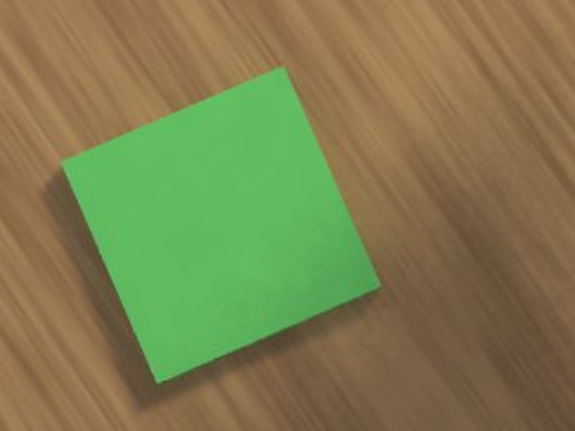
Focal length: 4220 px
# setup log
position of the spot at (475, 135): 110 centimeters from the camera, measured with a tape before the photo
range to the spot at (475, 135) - 110 centimeters
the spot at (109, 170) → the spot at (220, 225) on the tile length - 3.2 centimeters
